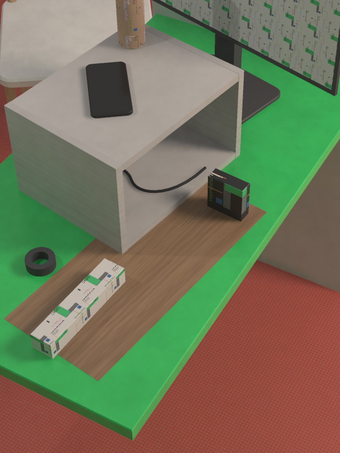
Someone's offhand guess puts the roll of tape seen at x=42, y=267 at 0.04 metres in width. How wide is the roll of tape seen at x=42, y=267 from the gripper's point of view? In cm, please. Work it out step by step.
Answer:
Depth ≈ 171.3 cm
Endpoints: (25, 264), (55, 259)
Span in pixels = √((55 − 25)² + (264 − 259)²) = 30 px
Focal length ≈ 950 px
Actual span = depth × span in pixels / focal length = 171.3 × 30 / 950 = 5.4 cm
